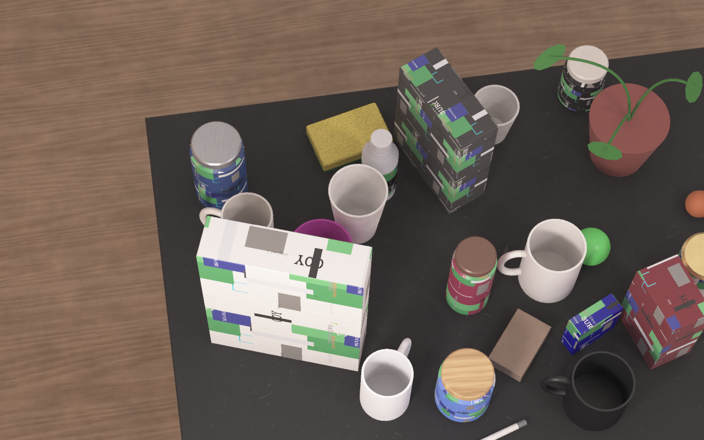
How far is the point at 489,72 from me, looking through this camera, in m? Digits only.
3.17
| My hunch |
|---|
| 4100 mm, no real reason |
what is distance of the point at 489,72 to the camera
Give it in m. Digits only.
3.17
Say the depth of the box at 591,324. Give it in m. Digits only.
2.07
